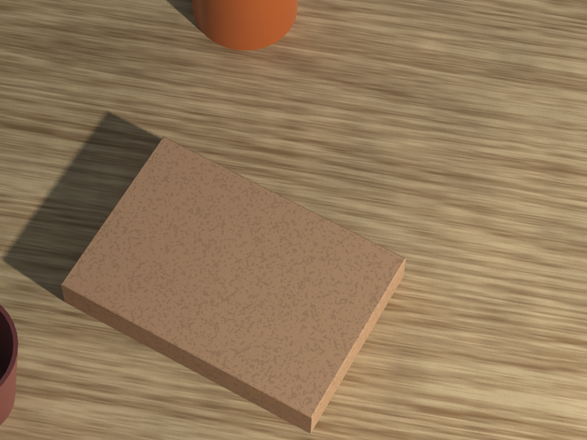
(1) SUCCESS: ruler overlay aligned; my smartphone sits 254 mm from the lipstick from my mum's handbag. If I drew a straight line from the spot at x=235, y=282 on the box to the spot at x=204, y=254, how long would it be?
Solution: roughly 30 mm
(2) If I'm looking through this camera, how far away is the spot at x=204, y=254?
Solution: roughly 1164 mm
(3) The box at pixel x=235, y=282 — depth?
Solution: roughly 1154 mm
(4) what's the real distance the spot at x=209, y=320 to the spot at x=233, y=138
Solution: roughly 161 mm
